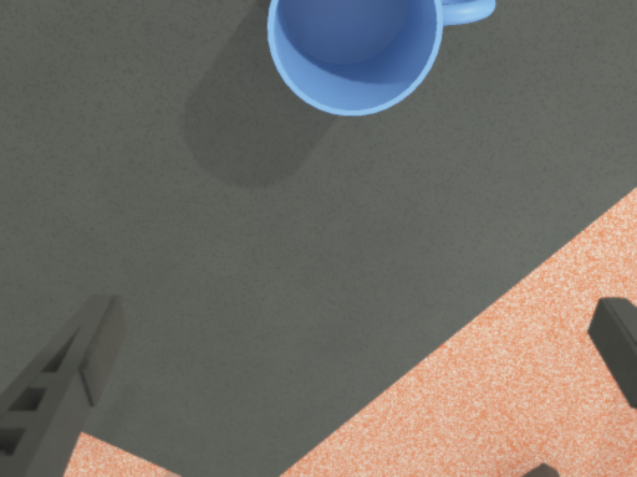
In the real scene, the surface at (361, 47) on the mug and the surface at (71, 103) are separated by 20.7 cm, point to point.
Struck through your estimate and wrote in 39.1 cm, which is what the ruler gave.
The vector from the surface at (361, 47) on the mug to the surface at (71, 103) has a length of 39.1 cm.
